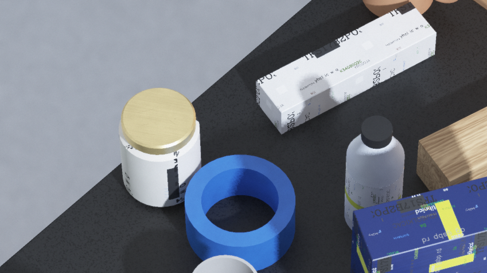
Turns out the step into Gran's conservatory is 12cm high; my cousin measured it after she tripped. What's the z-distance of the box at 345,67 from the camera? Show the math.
Physical span ≈ 6.0 cm
Edges: (332, 41), (359, 93)
Span in pixels = √((359 − 332)² + (93 − 41)²) = 59 px
Focal length ≈ 2650 px
Distance from the camera = focal length × physical span ÷ span in pixels = 2650 × 6.0 ÷ 59 = 269.5 cm
